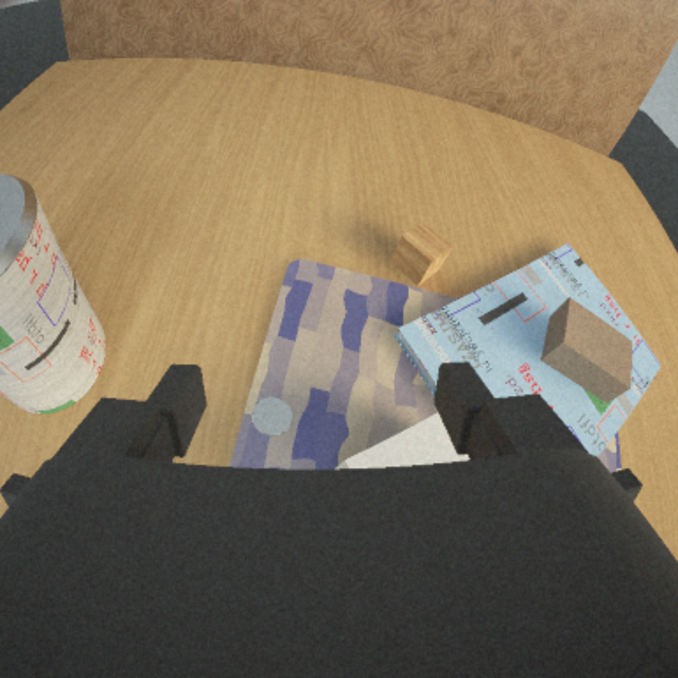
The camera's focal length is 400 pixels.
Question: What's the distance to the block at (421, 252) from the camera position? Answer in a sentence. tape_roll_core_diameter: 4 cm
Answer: The distance between the lens and the block at (421, 252) is 24.7 cm.

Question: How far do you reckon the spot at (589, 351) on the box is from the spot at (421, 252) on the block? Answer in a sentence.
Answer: A straight line from the spot at (589, 351) on the box to the spot at (421, 252) on the block would be 13 cm long.

